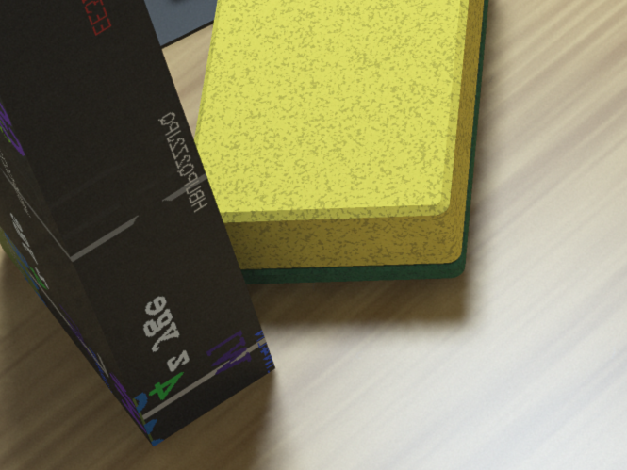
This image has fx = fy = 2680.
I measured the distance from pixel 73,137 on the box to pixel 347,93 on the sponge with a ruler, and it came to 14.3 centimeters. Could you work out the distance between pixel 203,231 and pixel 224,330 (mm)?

44 millimetres

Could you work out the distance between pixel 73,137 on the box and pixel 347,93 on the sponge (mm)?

143 millimetres

